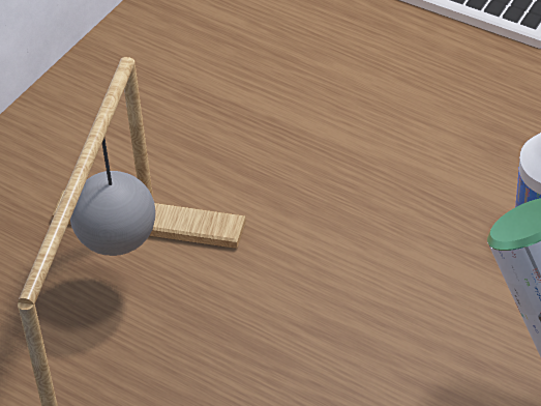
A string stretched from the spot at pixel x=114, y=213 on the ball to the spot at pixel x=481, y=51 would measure 1.5ft.
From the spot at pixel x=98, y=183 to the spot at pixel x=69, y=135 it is 0.7ft.
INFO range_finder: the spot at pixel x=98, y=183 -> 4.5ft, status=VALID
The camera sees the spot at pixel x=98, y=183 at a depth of 4.5ft.
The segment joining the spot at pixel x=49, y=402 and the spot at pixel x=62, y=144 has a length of 1.2ft.
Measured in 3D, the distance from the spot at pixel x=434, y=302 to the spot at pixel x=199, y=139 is 0.9ft.
